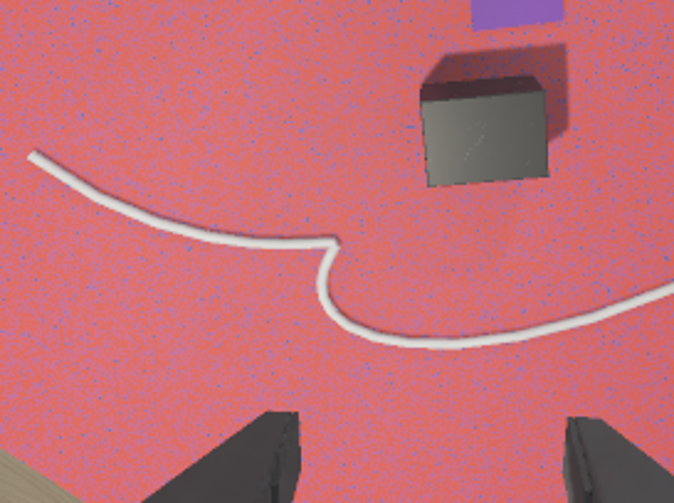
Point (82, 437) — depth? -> About 57.3 cm.
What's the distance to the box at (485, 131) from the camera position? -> About 41 cm.
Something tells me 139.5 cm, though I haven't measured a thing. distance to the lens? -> About 41 cm.
